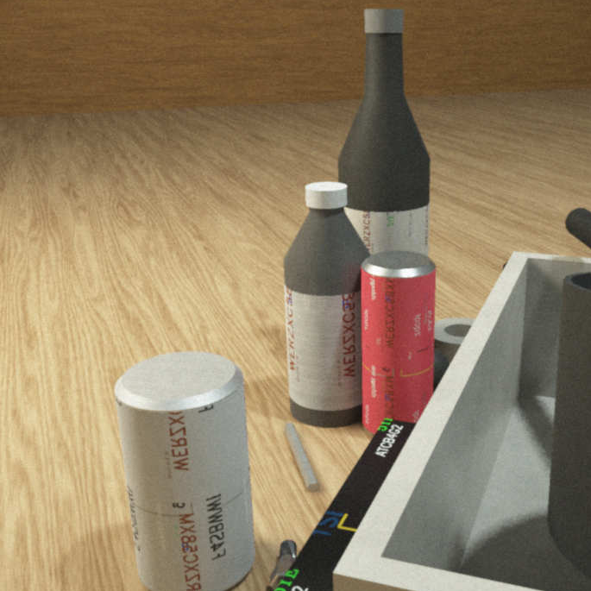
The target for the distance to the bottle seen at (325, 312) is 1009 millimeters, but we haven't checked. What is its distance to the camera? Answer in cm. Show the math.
Physical size: about 5.7 cm
Edges: (284, 302), (360, 306)
Size in pixels = sqrt((360 - 284)^2 + (306 - 302)^2) = 76 px
Focal length: about 790 px
Depth = focal length * physical size / size in pixels = 790 * 5.7 / 76 = 59.2 cm
